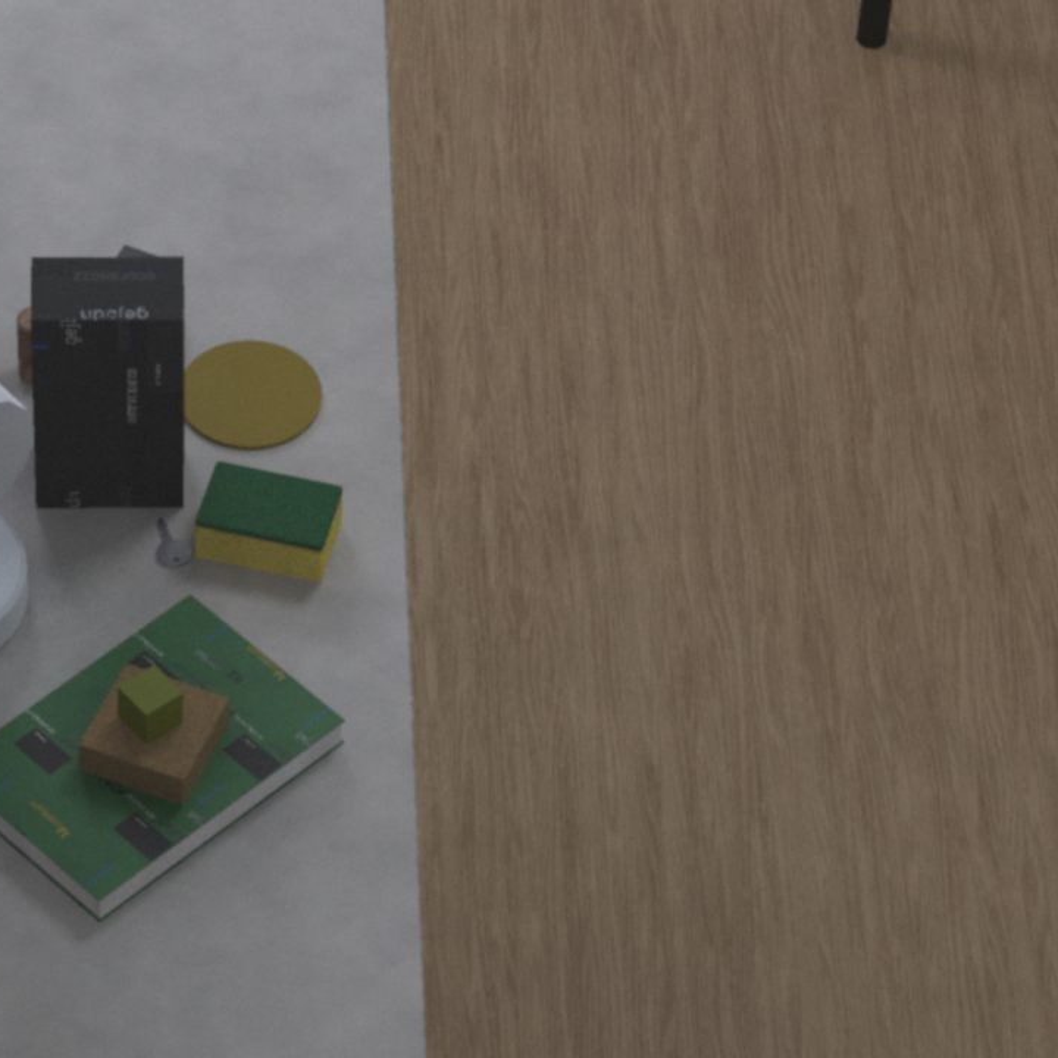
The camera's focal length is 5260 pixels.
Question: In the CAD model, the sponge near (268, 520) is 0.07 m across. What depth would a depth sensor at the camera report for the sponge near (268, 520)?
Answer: about 2.65 m

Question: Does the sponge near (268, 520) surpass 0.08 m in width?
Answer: no

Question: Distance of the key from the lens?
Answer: about 2.67 m

